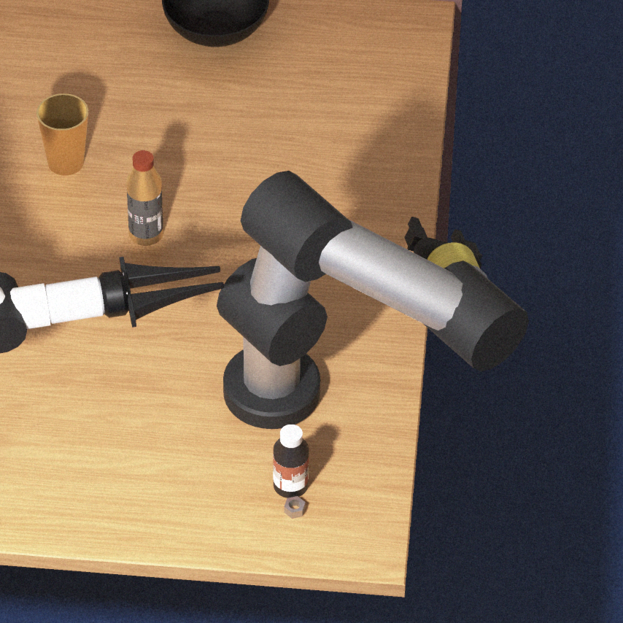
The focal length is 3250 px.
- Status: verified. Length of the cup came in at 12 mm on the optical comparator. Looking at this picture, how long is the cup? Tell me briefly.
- I think there's been a mix-up: it looks like 12 cm, not 12 mm.
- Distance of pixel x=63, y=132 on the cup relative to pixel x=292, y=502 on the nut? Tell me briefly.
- Roughly 70 cm.
